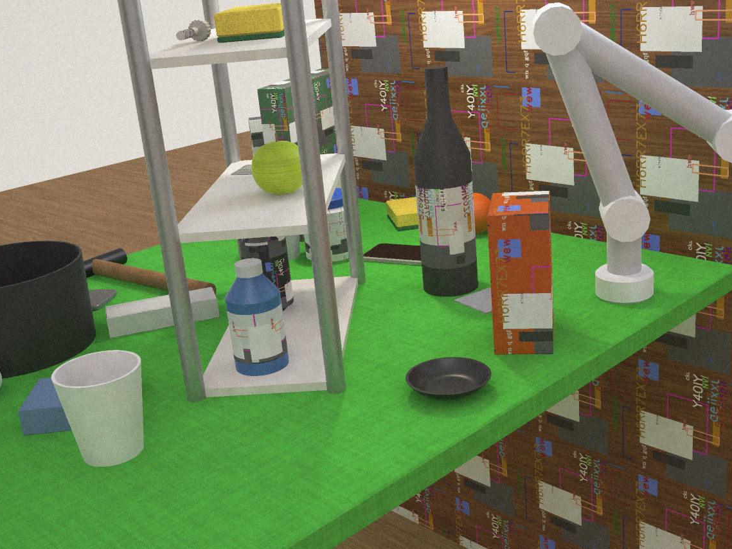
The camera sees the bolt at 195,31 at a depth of 105.2 centimeters.
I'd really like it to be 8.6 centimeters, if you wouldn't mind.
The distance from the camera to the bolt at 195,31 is 105.2 centimeters.
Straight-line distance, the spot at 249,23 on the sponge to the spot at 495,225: 34.5 centimeters.
